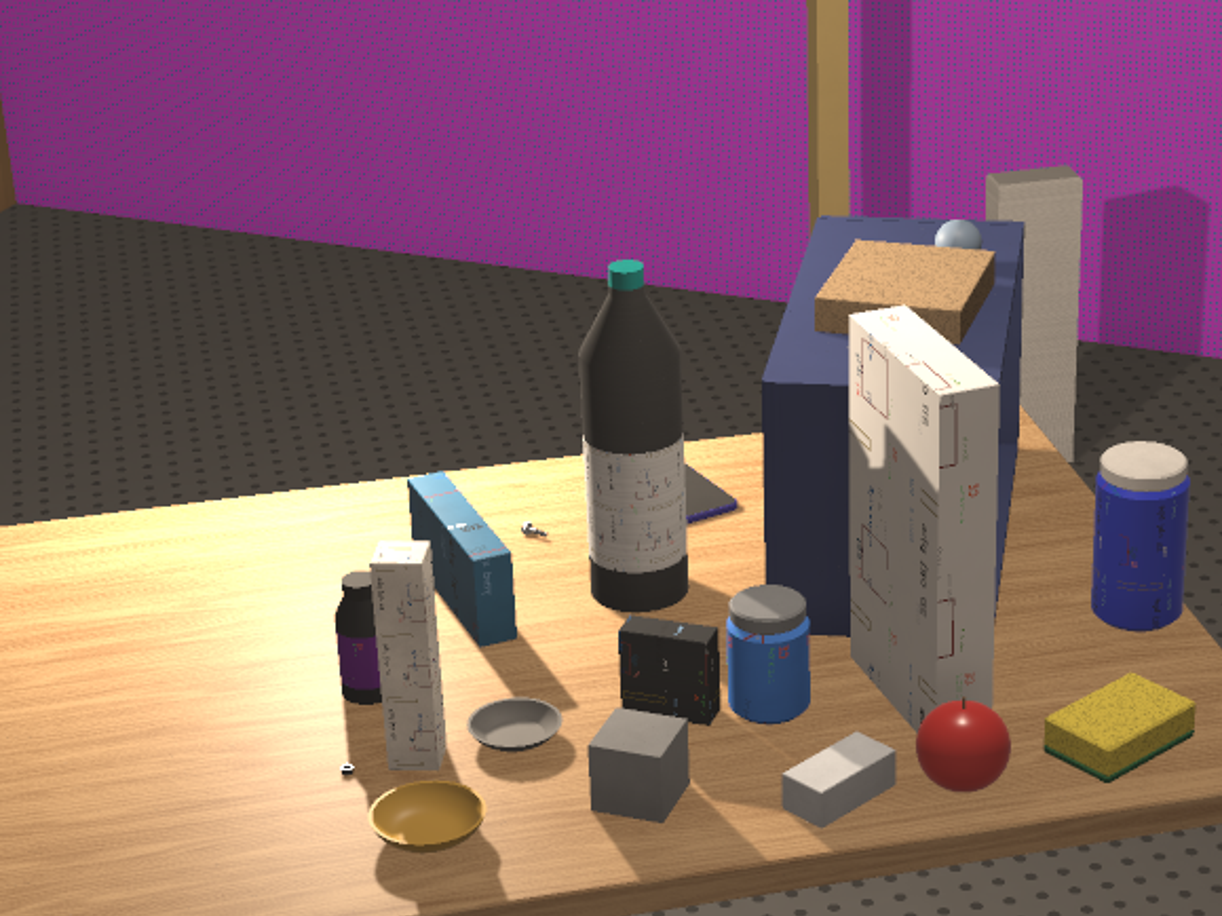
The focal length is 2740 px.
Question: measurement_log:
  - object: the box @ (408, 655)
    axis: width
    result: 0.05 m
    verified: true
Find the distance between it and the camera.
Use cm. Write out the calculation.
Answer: Real span = 5.0 cm (from the question)
Opposite edges: (379, 657), (438, 652)
Apparent span = √((438 - 379)² + (657 - 652)²) = 59 px
Distance from the camera = focal length × real span / apparent span = 2740 × 5.0 / 59 = 232.2 cm
